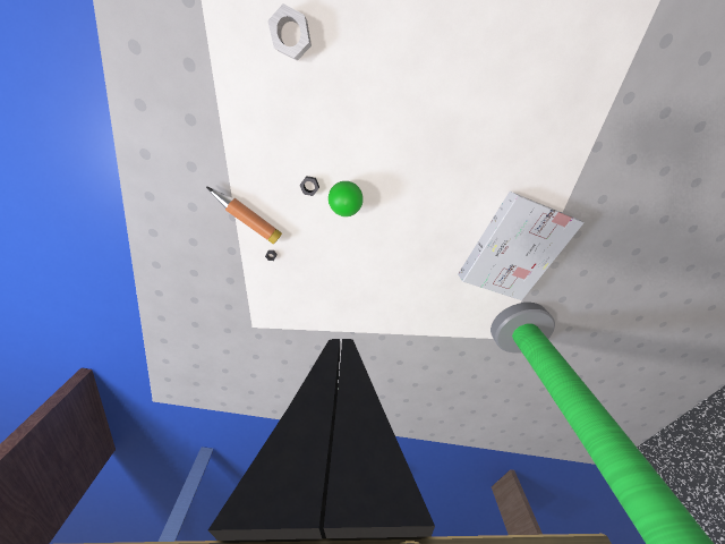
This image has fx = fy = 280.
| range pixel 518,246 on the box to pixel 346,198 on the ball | 8.9 inches. |
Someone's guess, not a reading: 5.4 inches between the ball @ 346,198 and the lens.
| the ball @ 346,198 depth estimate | 11.6 inches. |
